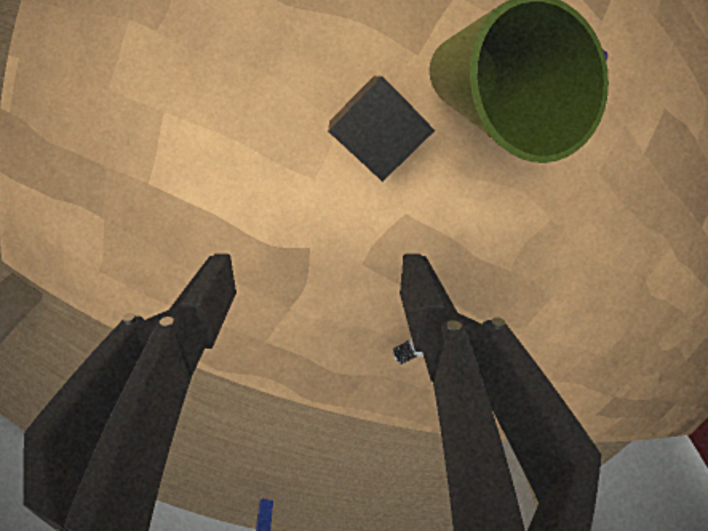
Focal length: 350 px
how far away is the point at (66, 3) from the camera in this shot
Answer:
~13.6 centimetres
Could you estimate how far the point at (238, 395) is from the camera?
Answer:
~179.6 centimetres
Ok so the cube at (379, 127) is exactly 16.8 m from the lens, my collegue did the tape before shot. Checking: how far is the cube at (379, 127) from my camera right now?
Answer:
I think there's been a mix-up: it looks like 16.8 centimetres, not 16.8 m.
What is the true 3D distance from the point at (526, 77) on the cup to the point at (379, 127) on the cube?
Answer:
~9 centimetres
